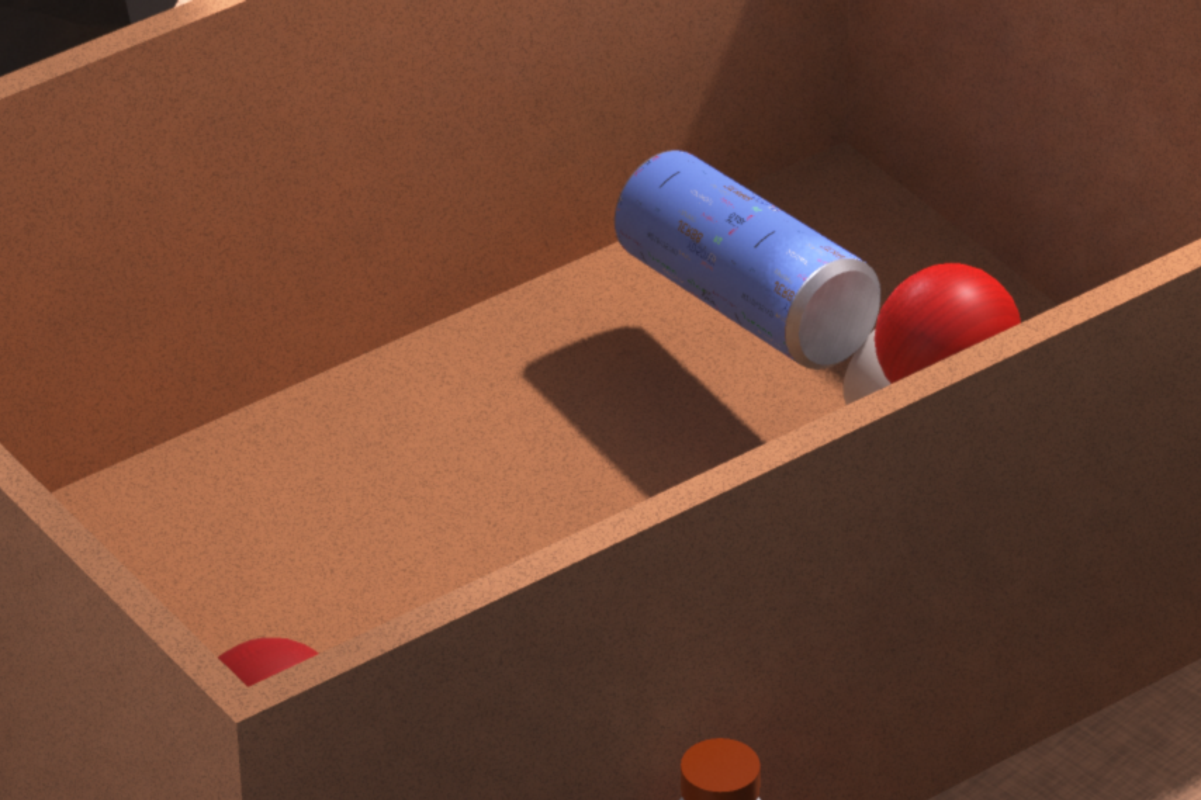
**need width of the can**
0.05 m.

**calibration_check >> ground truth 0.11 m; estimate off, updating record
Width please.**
0.11 m.

